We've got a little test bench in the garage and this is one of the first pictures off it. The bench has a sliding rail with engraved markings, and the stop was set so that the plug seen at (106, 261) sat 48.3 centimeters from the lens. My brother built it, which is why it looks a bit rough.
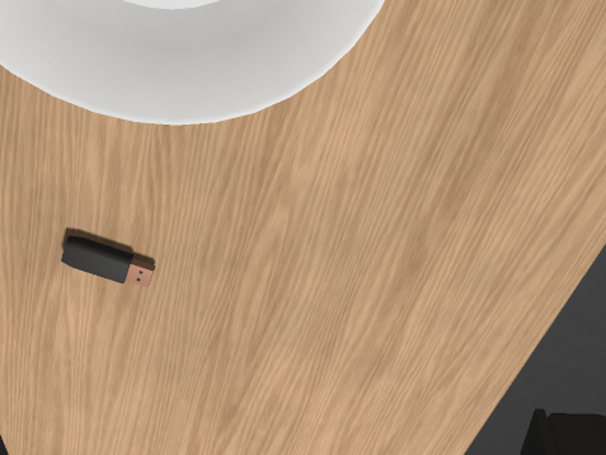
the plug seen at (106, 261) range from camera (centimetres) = 48.3
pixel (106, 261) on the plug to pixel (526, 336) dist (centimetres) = 31
